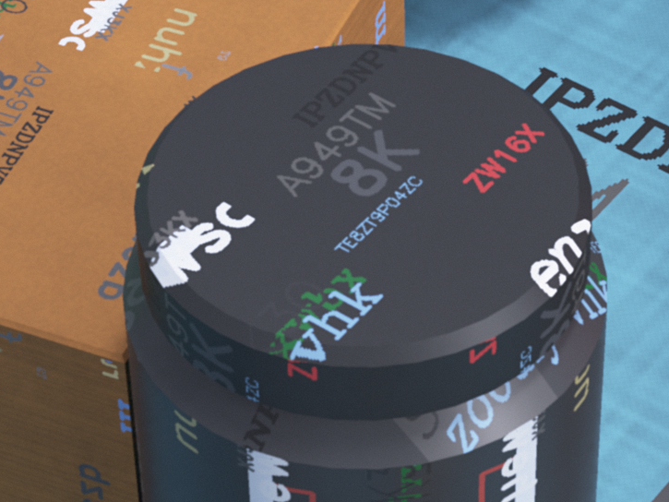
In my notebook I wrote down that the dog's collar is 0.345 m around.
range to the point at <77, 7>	0.554 m
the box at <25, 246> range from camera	0.514 m
